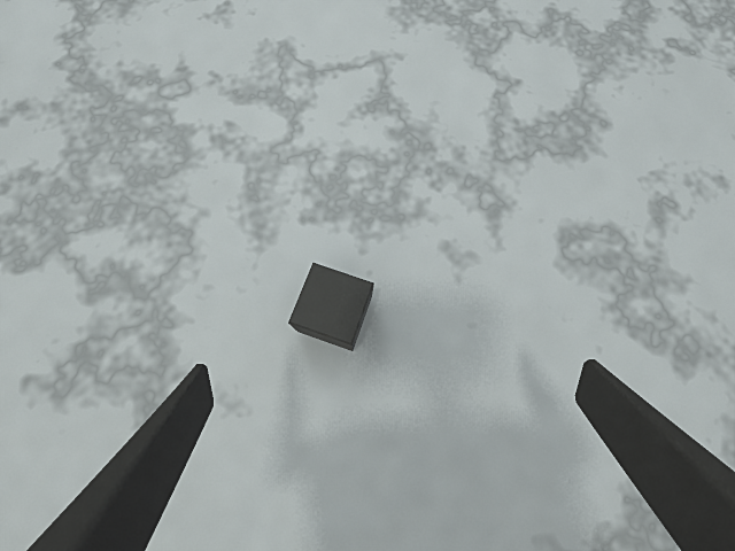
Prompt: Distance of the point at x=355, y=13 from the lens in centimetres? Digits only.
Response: 25.2

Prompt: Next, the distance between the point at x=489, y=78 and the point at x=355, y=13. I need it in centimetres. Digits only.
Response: 10

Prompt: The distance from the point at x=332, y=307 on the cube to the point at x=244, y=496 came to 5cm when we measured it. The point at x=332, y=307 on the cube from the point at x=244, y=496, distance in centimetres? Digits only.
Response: 5

